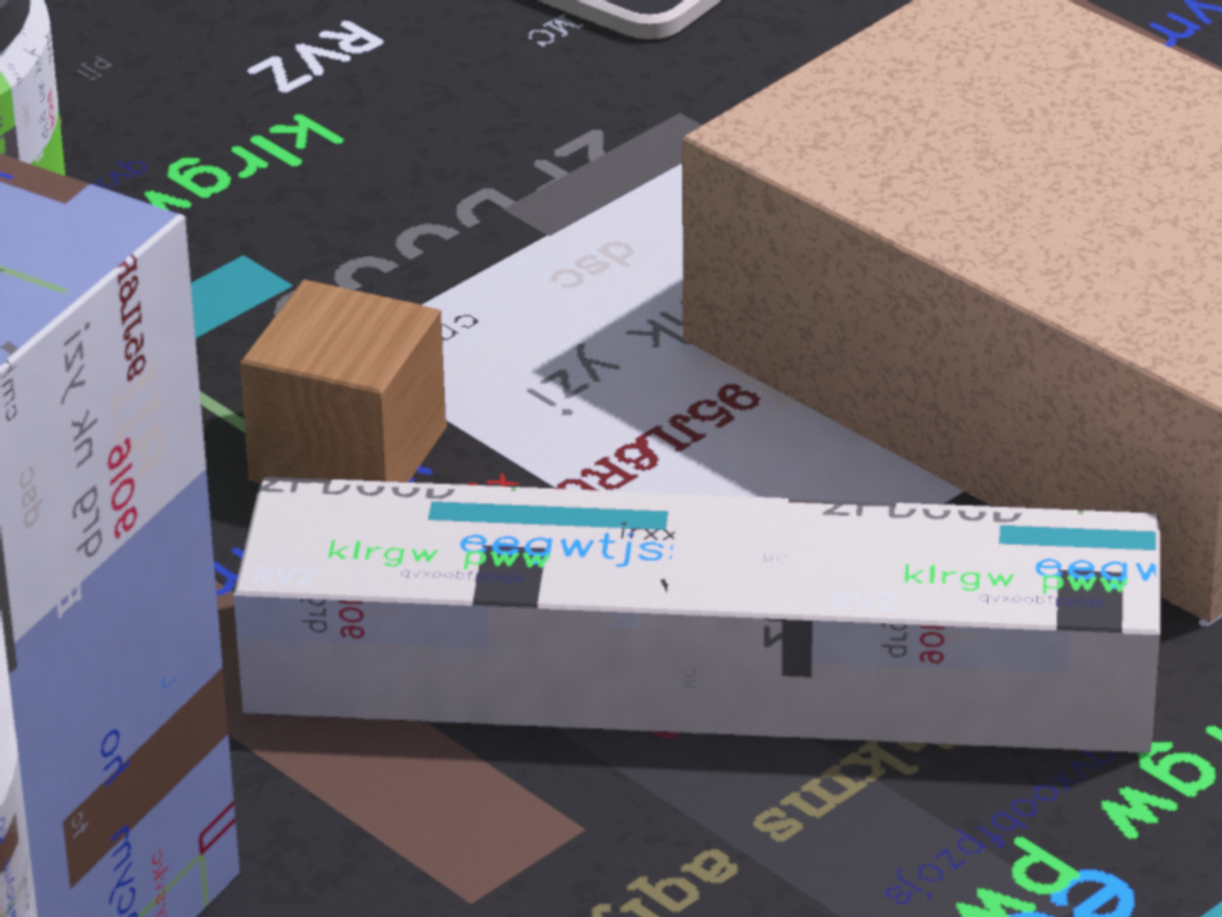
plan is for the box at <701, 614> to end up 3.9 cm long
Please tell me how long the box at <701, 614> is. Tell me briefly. My estimate is 20.9 cm.
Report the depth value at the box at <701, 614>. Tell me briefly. The box at <701, 614> sits about 109.4 cm away.
